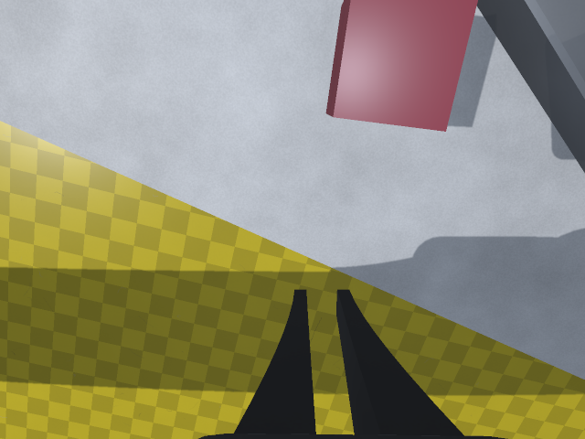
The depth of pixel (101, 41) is 0.15 m.
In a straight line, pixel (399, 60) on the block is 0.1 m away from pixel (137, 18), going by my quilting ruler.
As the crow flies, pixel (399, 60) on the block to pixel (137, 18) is 0.1 m.
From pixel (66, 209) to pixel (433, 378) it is 0.2 m.
